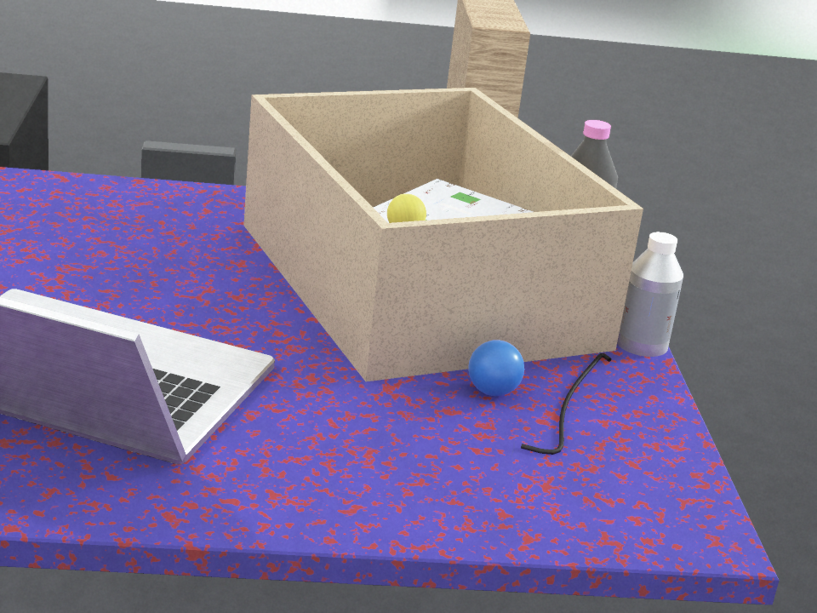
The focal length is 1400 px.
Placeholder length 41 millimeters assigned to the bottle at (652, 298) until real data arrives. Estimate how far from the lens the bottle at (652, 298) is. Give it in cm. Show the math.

Actual span ~ 13.8 cm
Endpoints: (640, 355), (665, 233)
Span in the image = sqrt((665 - 640)**2 + (355 - 233)**2) = 125 px
Distance = focal length * actual span / span in the image = 1400 * 13.8 / 125 = 154.6 cm
